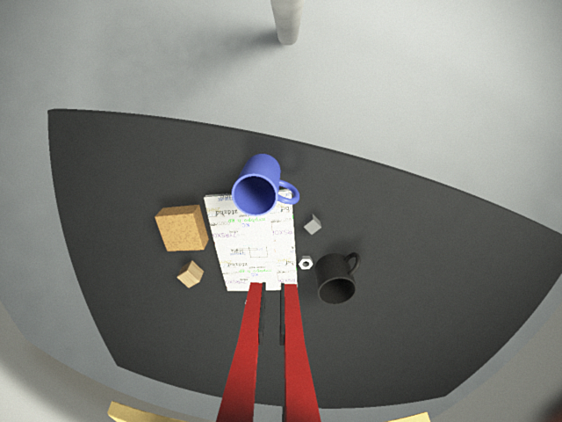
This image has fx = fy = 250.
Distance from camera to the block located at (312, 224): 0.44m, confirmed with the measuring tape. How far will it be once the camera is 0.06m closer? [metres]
0.38
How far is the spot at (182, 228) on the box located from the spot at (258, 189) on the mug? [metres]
0.156
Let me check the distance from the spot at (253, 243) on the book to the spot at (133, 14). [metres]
1.244
